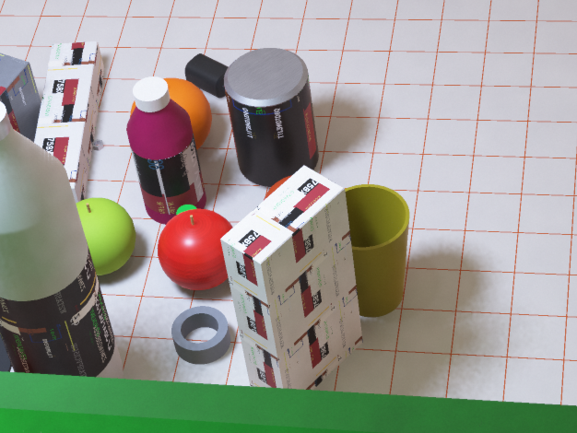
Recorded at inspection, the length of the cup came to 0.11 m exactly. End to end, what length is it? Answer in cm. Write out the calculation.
Actual span ≈ 11.0 cm (your figure)
So the length is 11.0 cm.
